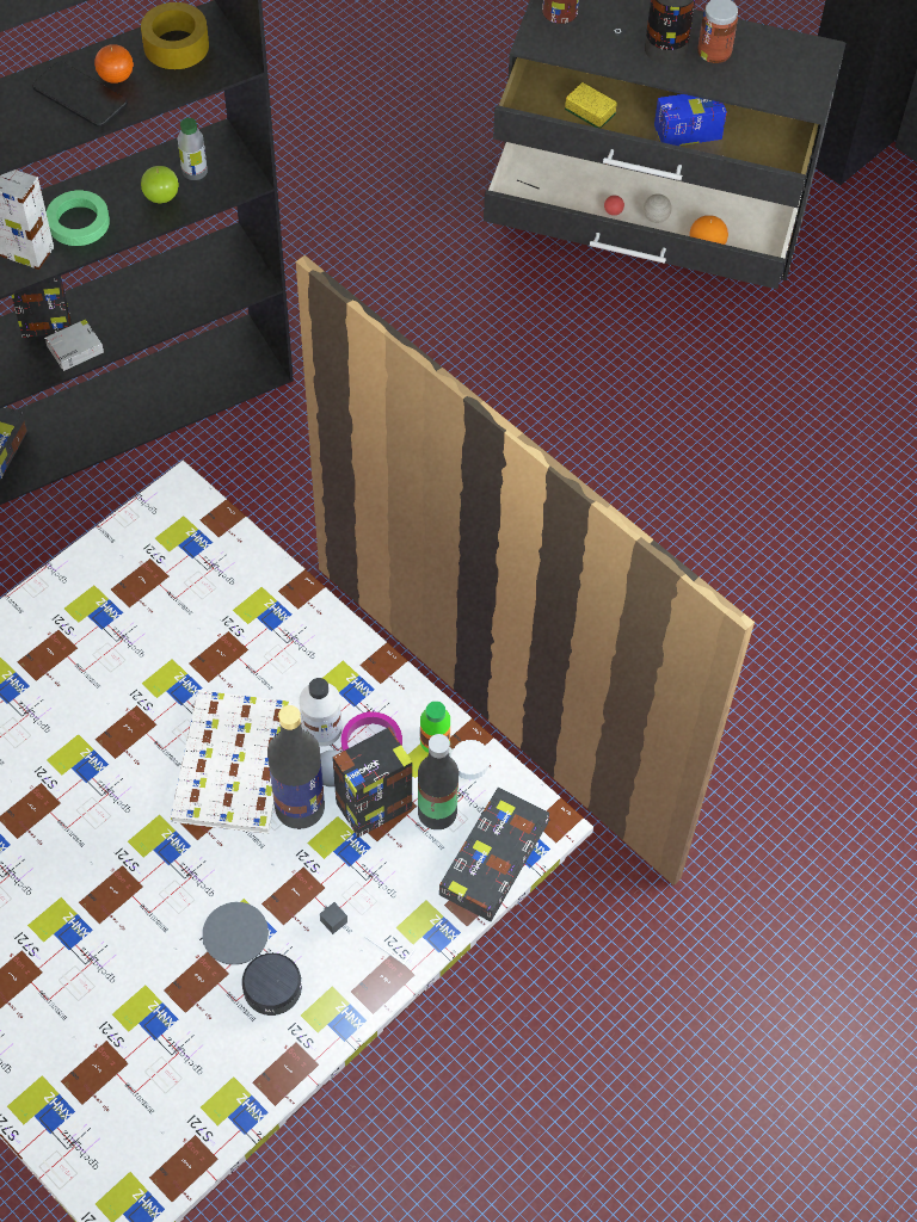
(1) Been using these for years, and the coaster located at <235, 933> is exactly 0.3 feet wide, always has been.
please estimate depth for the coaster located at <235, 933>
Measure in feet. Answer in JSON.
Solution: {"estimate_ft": 9.4}
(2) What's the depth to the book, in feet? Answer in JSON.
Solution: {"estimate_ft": 9.7}
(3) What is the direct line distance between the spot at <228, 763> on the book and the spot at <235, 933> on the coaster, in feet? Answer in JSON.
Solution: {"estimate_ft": 0.9}
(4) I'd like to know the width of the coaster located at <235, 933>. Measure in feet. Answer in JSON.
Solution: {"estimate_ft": 0.3}
